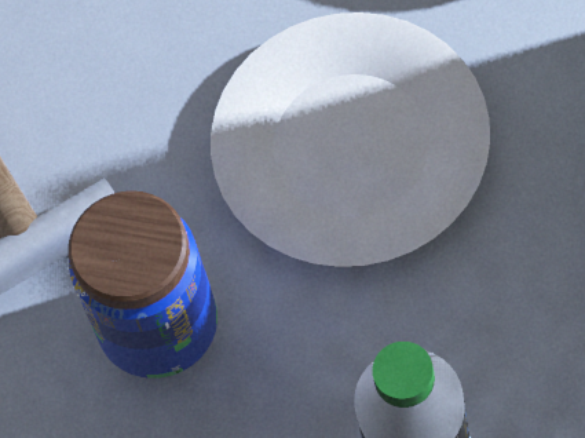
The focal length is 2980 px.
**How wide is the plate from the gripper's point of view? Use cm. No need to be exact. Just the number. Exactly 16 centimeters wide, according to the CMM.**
16

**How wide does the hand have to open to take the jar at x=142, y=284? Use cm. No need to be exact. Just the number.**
7

